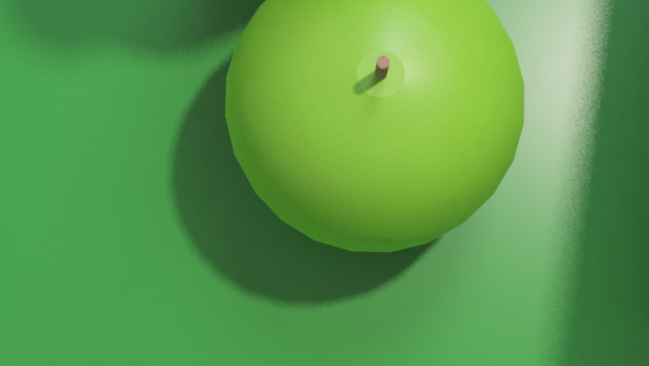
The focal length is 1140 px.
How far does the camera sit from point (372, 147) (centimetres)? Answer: Approximately 22.5 cm.
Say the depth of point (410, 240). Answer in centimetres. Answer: That's 24.4 cm.
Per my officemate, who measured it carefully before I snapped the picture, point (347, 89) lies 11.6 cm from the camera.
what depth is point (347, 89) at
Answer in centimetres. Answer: The camera is 11.6 cm from point (347, 89).
